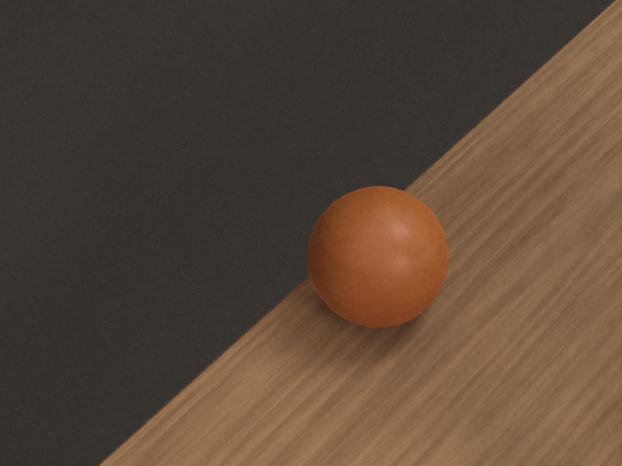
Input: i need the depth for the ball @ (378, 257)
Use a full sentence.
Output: The range from the camera to the ball @ (378, 257) is 67.8 centimetres.
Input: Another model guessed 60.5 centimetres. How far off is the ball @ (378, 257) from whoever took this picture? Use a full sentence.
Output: The z-distance from the camera to the ball @ (378, 257) is 67.8 centimetres.
